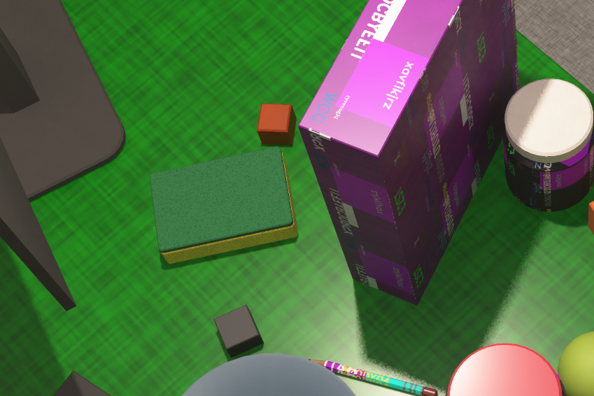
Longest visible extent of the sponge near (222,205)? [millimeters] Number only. 113
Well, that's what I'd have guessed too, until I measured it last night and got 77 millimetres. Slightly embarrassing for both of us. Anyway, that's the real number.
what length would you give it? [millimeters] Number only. 77
